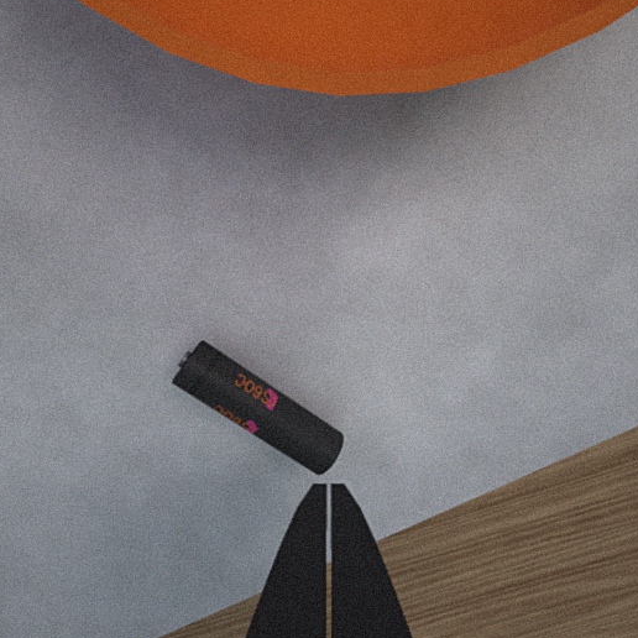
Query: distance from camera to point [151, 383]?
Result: 0.127 m
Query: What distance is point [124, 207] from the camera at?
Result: 0.109 m
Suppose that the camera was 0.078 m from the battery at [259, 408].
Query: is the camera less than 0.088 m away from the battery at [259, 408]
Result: yes
